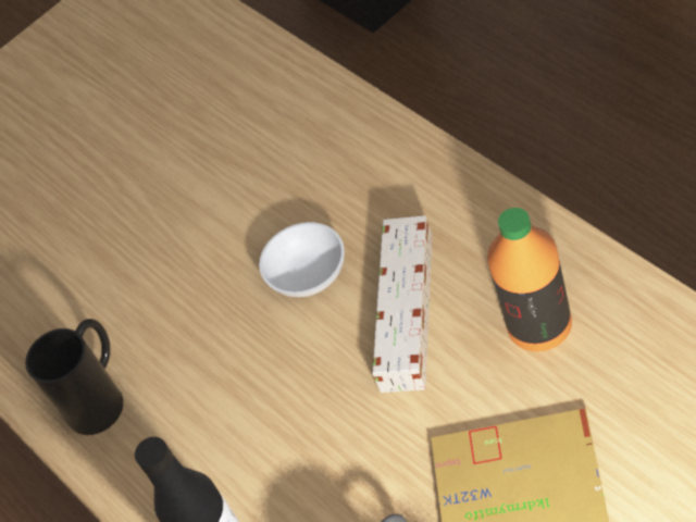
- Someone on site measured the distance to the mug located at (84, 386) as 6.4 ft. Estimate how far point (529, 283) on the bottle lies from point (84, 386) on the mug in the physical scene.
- Approx. 2 ft
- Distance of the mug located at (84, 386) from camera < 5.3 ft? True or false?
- False
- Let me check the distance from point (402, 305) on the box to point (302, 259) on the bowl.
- Approx. 0.7 ft
